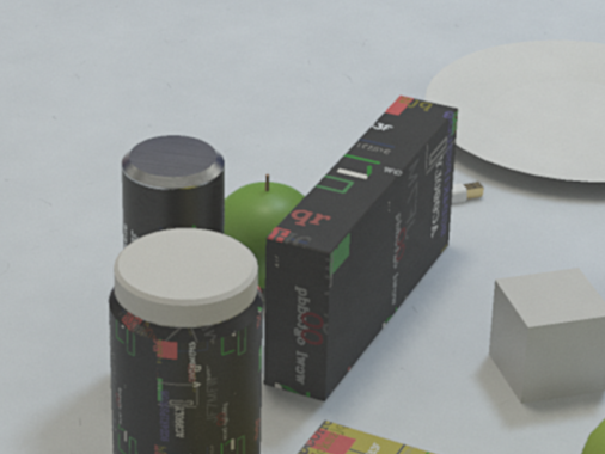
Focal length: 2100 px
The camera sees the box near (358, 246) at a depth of 110.8 cm.
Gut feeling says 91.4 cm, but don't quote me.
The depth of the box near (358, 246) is 110.8 cm.
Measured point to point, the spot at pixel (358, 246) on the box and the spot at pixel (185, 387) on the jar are 18.6 cm apart.
